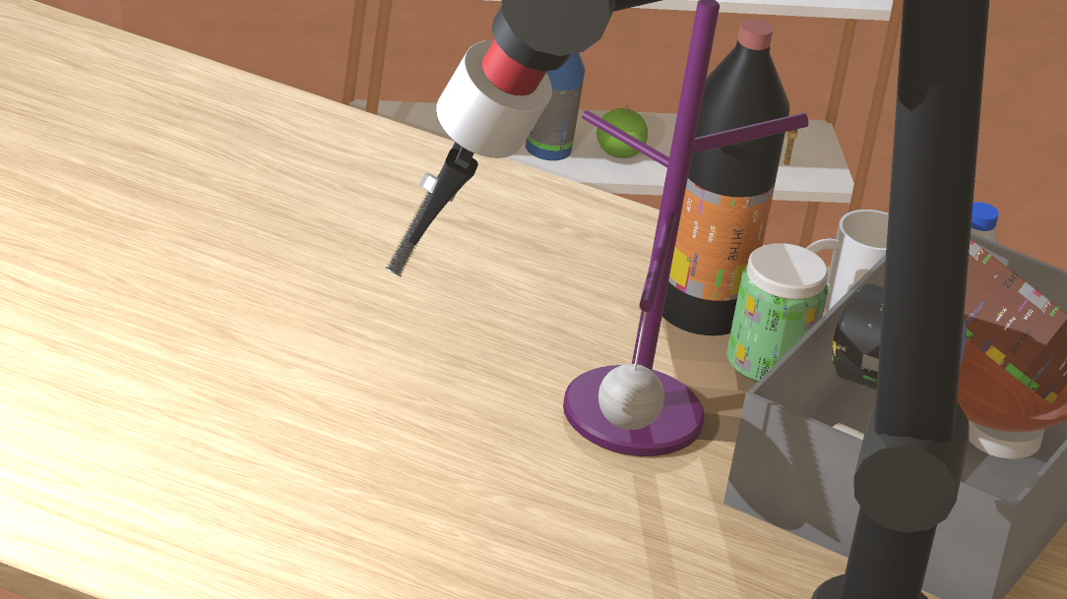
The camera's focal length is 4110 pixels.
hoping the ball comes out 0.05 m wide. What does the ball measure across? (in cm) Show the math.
Distance from the camera ≈ 351.3 cm
Edge pixels: (598, 396), (663, 396)
Size in the image = 663 - 598 = 65 px
Physical size = distance from the camera × size in the image / focal length = 351.3 × 65 / 4110 = 5.6 cm
